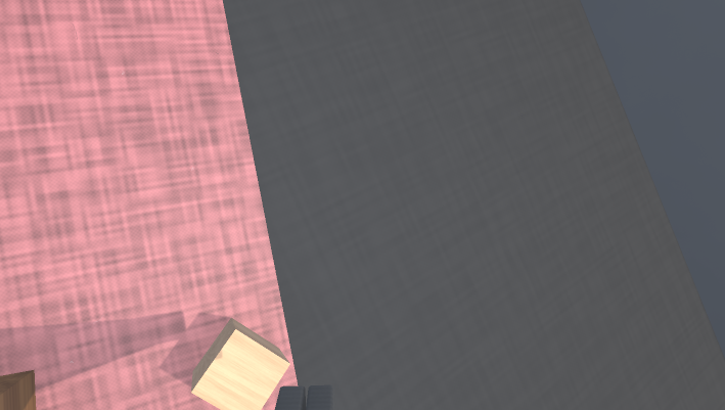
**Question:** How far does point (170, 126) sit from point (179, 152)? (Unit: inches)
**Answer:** roughly 0.5 inches

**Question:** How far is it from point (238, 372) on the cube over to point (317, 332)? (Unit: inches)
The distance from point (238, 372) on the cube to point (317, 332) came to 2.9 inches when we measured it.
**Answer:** 2.9 inches

